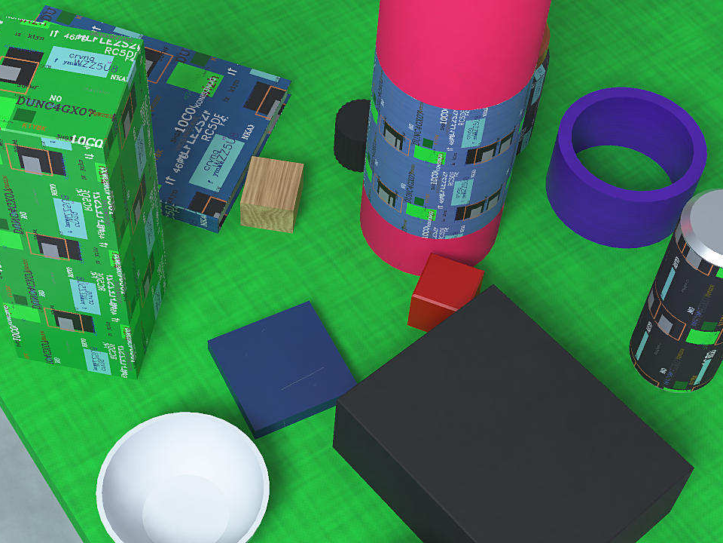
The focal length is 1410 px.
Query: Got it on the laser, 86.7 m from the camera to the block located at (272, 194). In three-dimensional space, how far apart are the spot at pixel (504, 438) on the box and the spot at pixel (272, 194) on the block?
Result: I'd say 22.5 centimeters.
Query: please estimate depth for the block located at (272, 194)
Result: It looks closer to 86.7 centimeters, so I'd double-check that 86.7 m.
